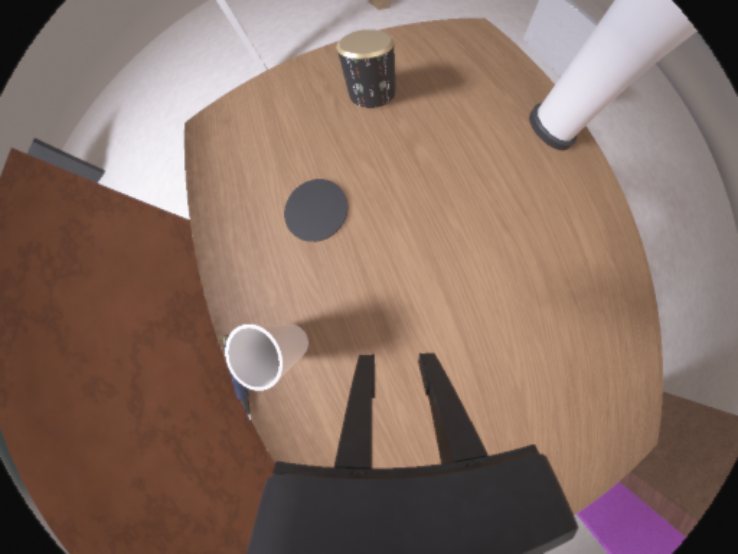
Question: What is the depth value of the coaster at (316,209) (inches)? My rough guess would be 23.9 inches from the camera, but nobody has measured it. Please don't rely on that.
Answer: 12.7

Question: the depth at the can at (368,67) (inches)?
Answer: 9.6

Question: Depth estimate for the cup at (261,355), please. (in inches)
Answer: 10.8

